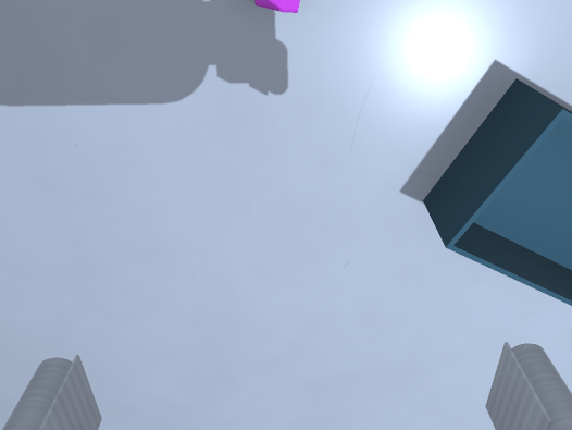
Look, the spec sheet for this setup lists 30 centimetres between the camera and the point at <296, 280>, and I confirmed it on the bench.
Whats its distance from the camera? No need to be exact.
The camera is 30 centimetres from the point at <296, 280>.

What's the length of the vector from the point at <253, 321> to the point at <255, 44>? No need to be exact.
19 centimetres

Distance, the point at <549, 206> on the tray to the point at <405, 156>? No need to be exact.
Straight line: 9 centimetres.

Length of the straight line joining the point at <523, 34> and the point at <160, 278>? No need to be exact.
It comes to 25 centimetres.

